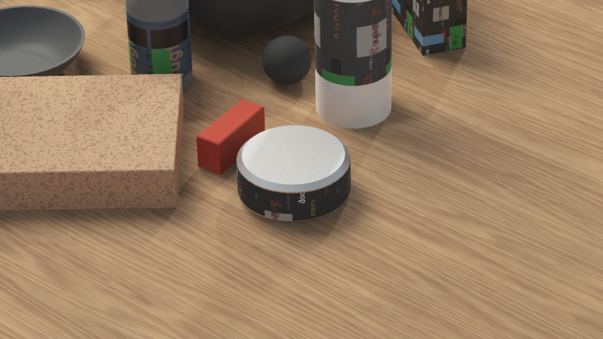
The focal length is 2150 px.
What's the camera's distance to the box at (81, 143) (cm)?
162

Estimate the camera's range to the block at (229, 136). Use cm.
163

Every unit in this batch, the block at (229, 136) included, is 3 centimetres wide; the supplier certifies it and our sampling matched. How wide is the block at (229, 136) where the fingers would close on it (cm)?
3

